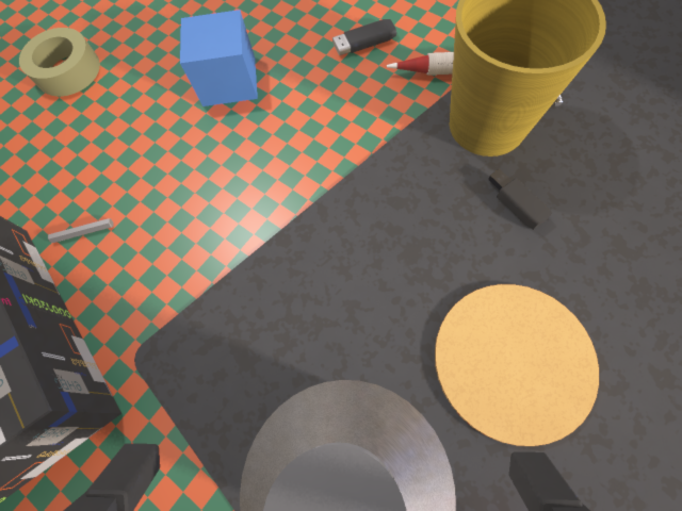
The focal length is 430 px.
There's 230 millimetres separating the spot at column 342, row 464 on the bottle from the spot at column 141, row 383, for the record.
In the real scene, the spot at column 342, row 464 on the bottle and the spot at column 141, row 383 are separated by 230 millimetres, point to point.
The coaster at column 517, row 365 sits 270 millimetres from the camera.
